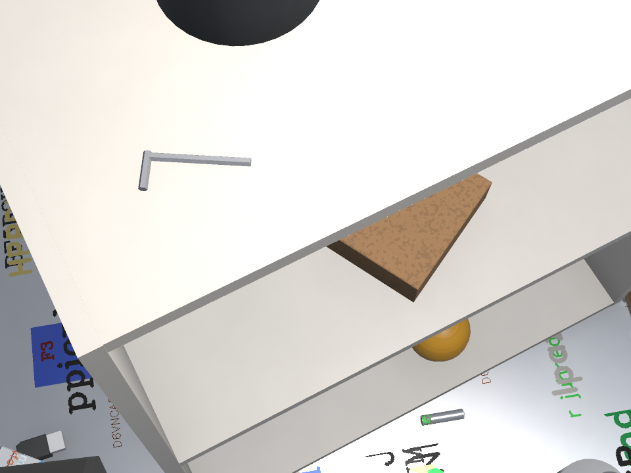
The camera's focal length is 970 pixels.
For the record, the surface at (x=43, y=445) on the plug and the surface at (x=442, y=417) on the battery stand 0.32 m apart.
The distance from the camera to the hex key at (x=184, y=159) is 0.345 m.
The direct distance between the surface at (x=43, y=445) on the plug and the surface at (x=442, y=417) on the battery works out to 0.32 m.
